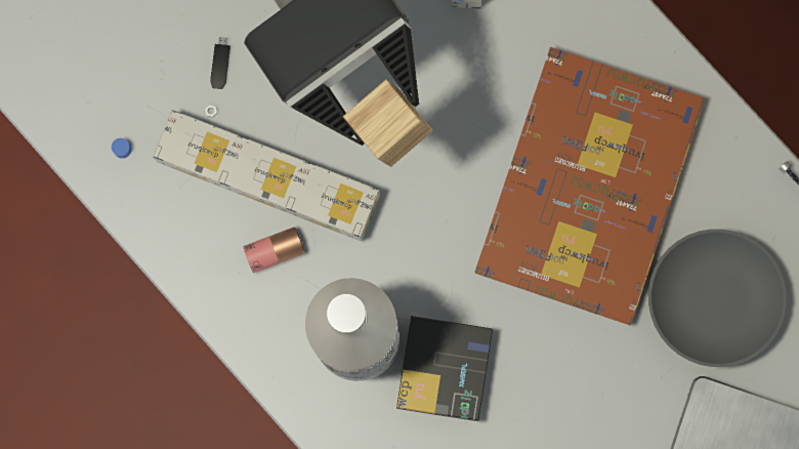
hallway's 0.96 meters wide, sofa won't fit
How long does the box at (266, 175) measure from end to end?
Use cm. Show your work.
Distance ≈ 244.1 cm
Endpoints: (162, 135), (371, 216)
Size in pixels = sqrt((371 - 162)^2 + (216 - 135)^2) = 224 px
Focal length ≈ 2740 px
Physical size = distance * size in pixels / focal length = 244.1 * 224 / 2740 = 20.0 cm
